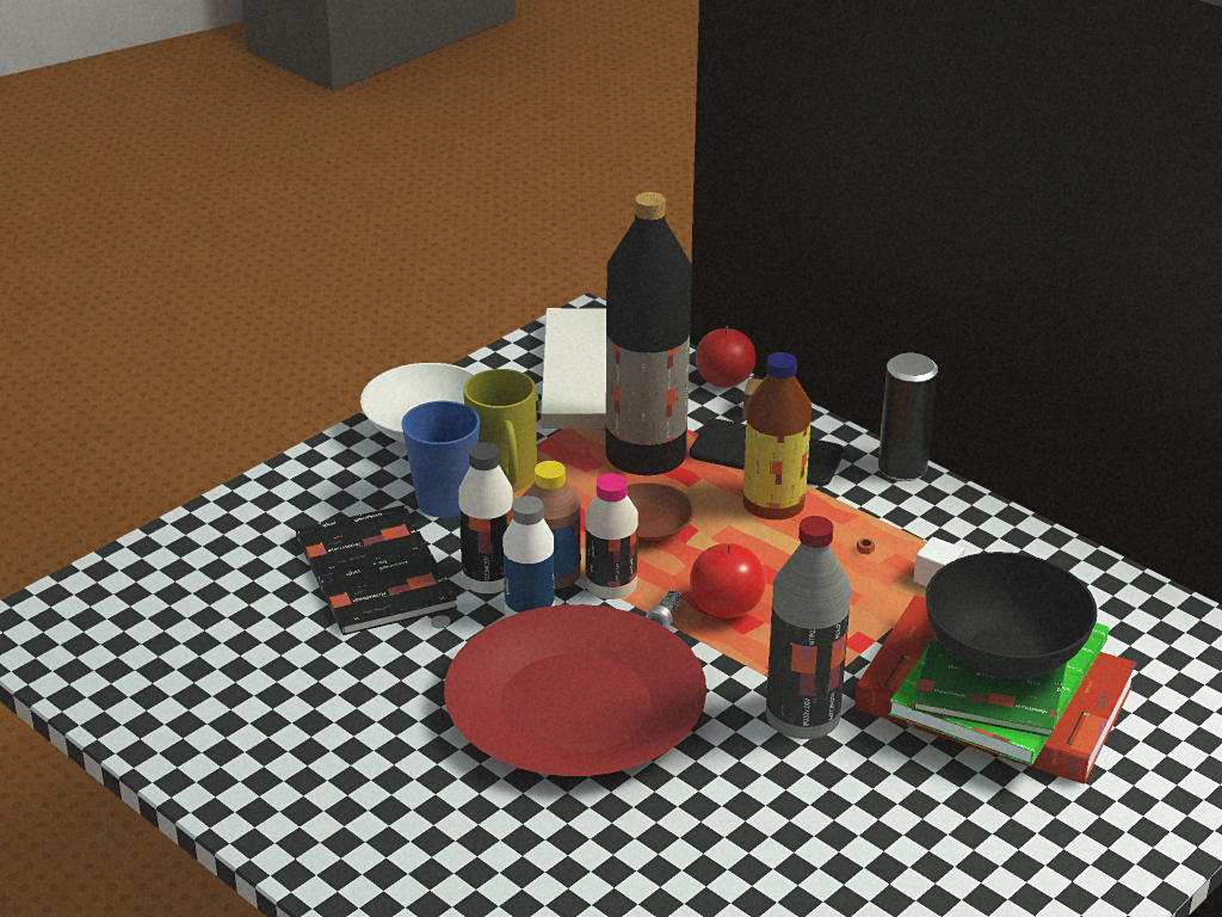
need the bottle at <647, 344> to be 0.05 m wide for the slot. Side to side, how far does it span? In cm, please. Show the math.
Distance ≈ 231.5 cm
Edge pixels: (606, 333), (689, 333)
Span in the image = 689 - 606 = 83 px
Focal length ≈ 2230 px
Physical span = distance * span in the image / focal length = 231.5 * 83 / 2230 = 8.6 cm
